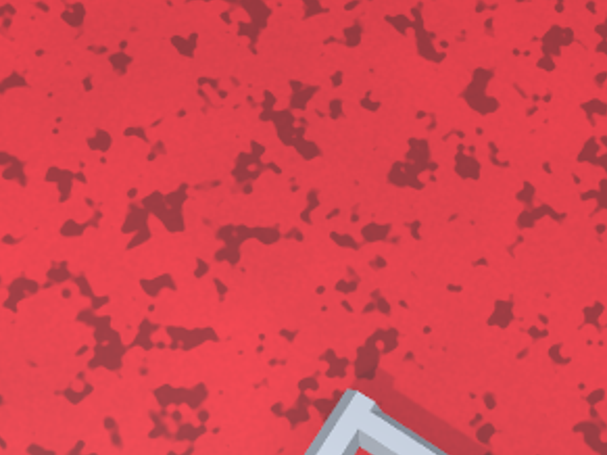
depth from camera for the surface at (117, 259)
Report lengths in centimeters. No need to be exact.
around 19cm
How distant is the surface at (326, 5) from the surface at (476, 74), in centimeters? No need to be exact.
around 2cm
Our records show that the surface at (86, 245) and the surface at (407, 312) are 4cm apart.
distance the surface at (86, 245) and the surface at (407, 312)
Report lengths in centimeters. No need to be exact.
4cm
